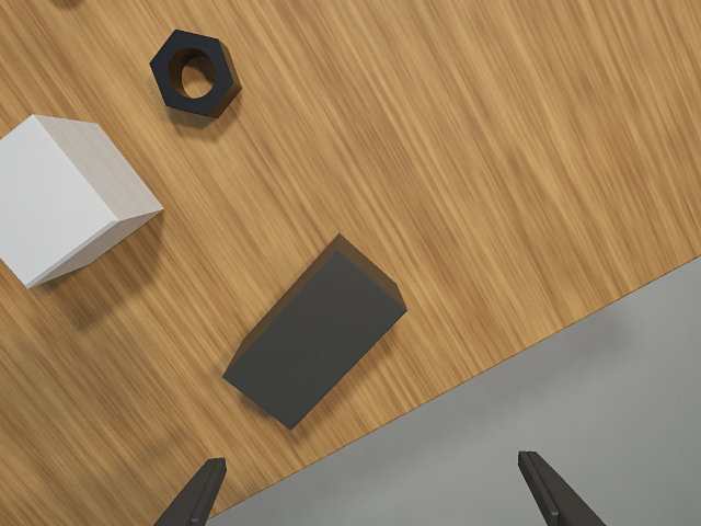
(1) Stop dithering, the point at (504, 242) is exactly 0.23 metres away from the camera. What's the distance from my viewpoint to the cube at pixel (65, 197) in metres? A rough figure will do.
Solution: 0.17 metres
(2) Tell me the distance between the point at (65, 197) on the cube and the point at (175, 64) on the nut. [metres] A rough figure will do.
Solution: 0.07 metres
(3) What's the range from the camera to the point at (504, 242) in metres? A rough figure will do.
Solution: 0.23 metres
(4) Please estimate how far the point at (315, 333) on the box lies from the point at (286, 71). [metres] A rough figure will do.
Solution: 0.12 metres
